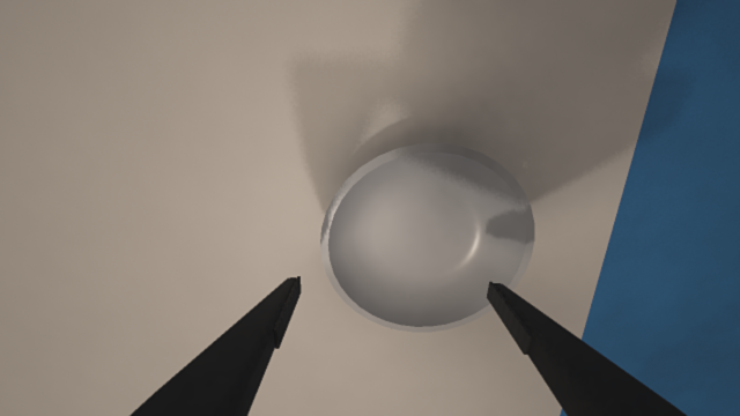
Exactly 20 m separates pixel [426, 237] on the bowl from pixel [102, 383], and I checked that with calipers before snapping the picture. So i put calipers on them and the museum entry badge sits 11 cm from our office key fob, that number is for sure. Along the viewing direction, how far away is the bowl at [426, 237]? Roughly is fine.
12 cm
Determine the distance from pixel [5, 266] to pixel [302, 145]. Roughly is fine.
16 cm
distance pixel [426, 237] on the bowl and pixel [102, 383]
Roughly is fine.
Roughly 20 cm. The 20 m figure must have the wrong number or unit.
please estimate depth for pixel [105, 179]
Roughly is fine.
12 cm
